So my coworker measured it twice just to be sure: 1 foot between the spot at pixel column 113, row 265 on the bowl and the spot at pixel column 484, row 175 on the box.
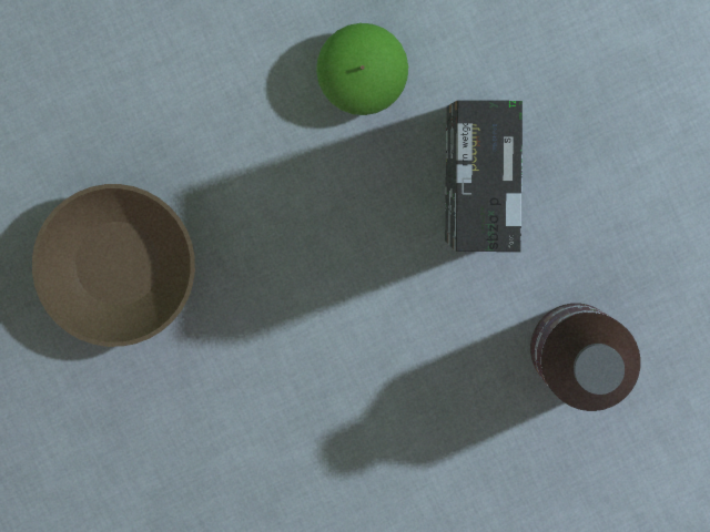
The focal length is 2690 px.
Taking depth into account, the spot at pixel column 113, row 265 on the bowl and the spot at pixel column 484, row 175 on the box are 1 foot apart.
